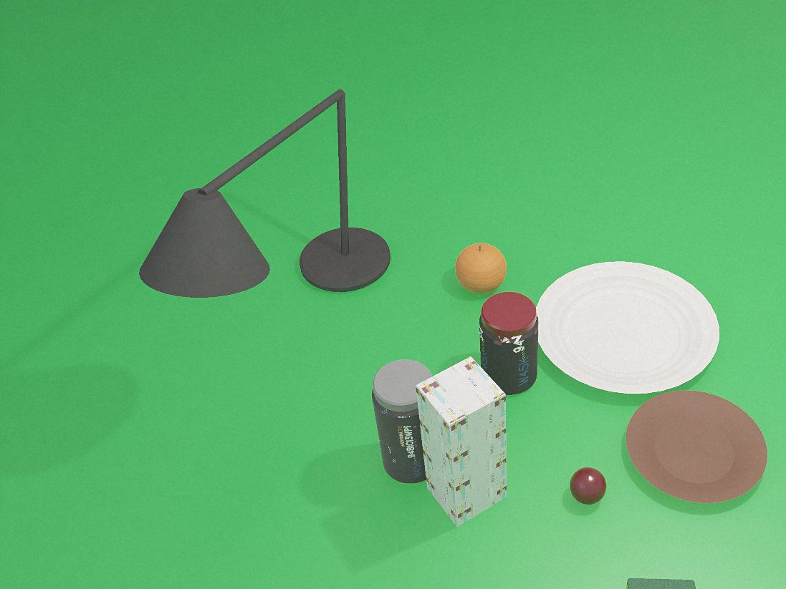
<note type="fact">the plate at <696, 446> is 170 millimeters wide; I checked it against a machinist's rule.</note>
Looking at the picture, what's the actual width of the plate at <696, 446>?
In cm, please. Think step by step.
Actual size ≈ 17.0 cm (as stated)
No estimate is needed, so the answer is 17.0 cm.
